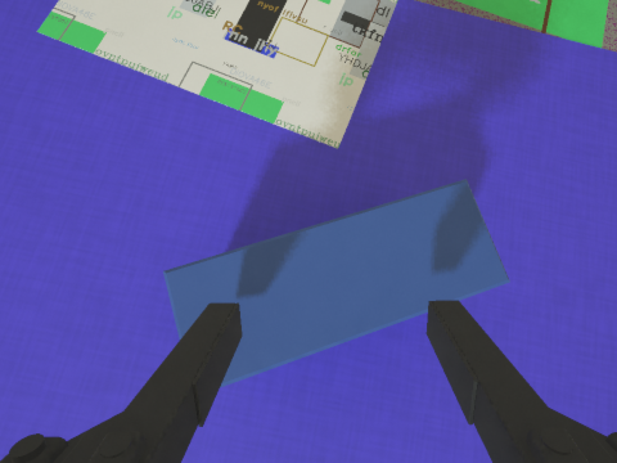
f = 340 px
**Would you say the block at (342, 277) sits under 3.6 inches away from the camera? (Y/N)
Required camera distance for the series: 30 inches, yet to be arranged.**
N

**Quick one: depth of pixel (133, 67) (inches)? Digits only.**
9.2

